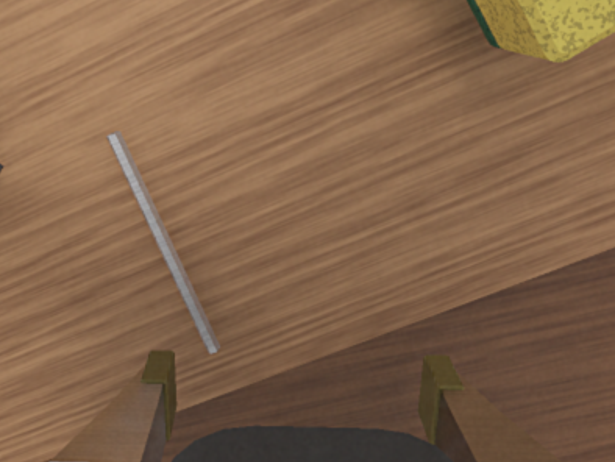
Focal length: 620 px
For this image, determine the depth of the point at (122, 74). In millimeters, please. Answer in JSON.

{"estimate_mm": 161}

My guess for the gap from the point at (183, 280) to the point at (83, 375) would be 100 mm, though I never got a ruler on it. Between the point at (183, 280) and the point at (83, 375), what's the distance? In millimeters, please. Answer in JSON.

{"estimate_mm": 49}

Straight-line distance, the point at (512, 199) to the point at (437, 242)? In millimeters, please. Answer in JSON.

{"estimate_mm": 24}

